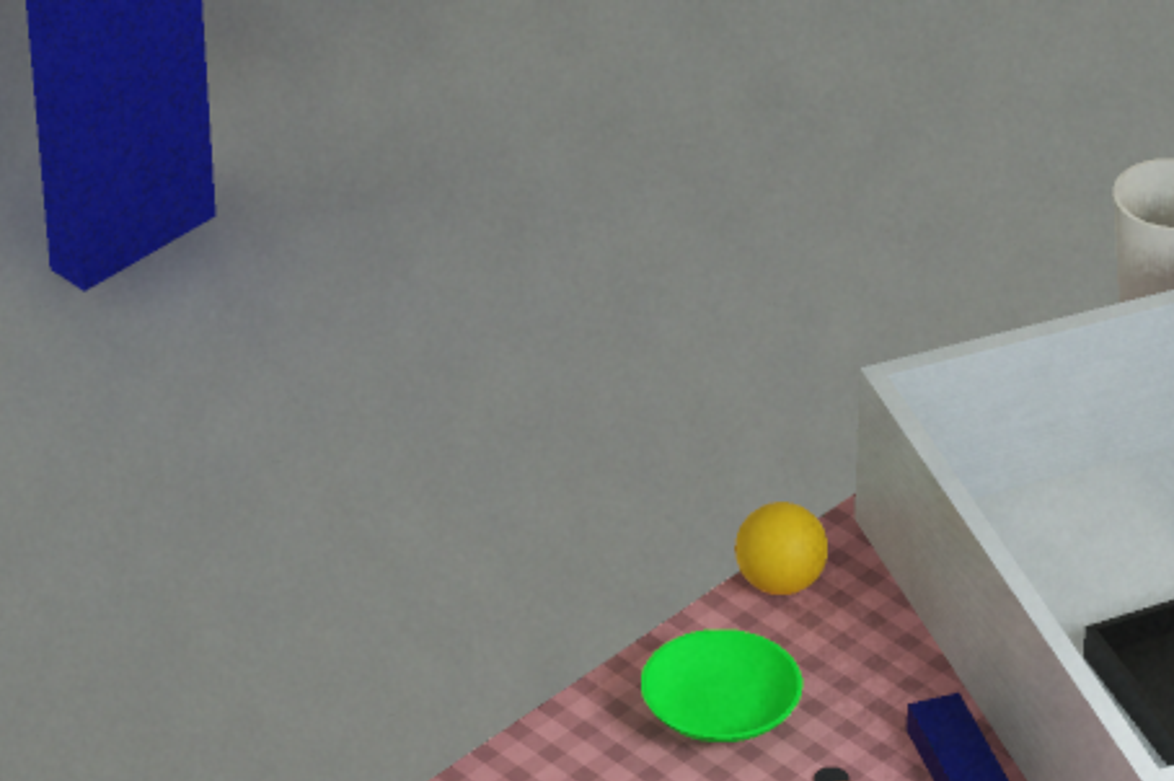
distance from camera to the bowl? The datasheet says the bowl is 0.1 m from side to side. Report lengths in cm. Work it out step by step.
True span ≈ 10.0 cm (your figure)
Opposite edges: (642, 685), (800, 685)
Span in pixels = 800 − 642 = 158 px
Focal length ≈ 5250 px
Depth = focal length × true span ÷ span in pixels = 5250 × 10.0 ÷ 158 = 332.3 cm
